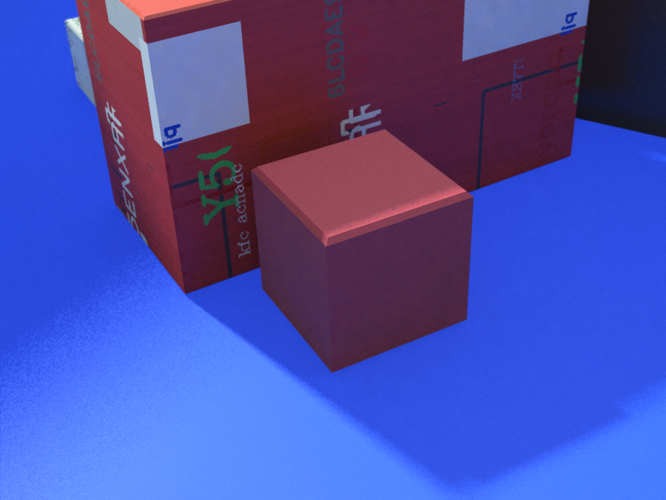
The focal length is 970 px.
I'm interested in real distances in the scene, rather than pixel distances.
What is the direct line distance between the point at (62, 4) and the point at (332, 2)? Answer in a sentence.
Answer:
The point at (62, 4) and the point at (332, 2) are 291 millimetres apart.
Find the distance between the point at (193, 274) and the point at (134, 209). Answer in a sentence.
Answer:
Measured point to point, the point at (193, 274) and the point at (134, 209) are 40 millimetres apart.
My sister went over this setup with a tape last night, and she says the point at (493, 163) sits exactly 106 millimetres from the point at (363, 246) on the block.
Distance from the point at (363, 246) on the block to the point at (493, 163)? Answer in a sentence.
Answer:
The direct distance between the point at (363, 246) on the block and the point at (493, 163) works out to 106 millimetres.
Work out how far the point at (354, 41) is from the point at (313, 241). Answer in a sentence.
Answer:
The Euclidean distance from the point at (354, 41) to the point at (313, 241) measures 69 millimetres.
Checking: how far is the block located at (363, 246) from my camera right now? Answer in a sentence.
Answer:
Relative to the camera, the block located at (363, 246) sits at a depth of 240 millimetres.
